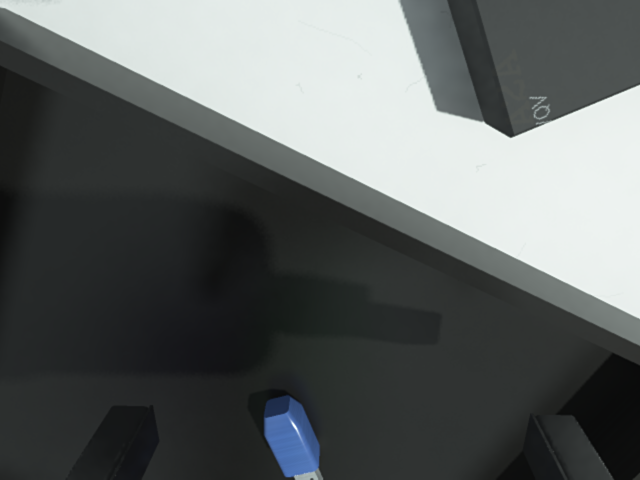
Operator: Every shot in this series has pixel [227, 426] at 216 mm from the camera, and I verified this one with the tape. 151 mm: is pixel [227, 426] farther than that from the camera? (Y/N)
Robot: Y
